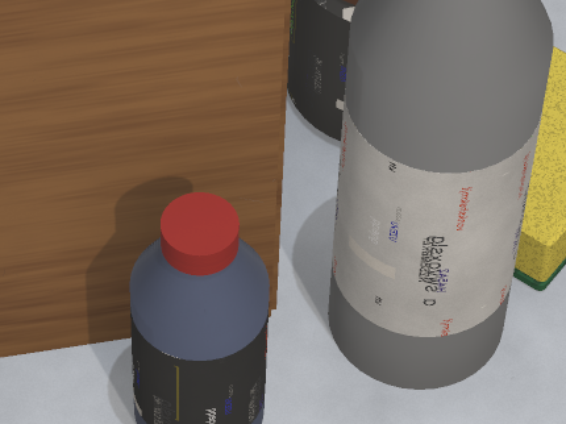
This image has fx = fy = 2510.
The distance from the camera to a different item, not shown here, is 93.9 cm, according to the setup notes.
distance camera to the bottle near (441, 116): 91.8 cm.
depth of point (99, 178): 98.3 cm.
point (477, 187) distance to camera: 95.5 cm.
